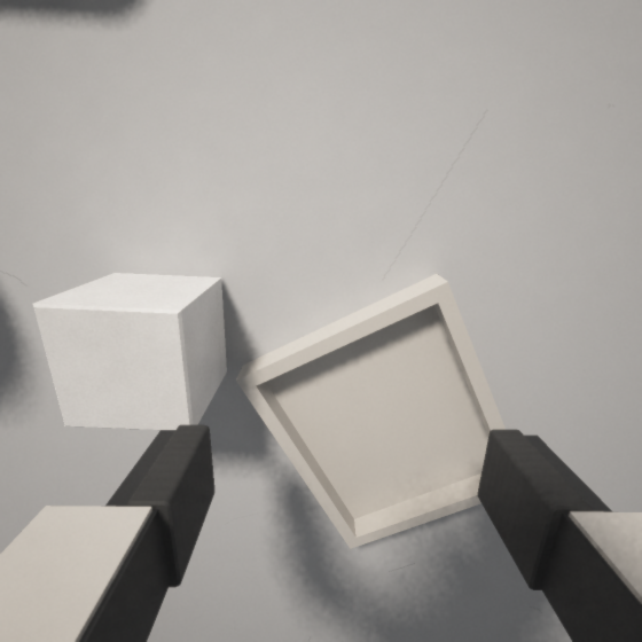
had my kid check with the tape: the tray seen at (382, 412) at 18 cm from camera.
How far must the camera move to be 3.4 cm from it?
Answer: 14.6 cm
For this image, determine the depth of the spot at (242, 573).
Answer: 23 cm
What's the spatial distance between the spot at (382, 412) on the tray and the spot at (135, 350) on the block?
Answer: 12.1 cm
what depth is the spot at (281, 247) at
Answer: 15.4 cm
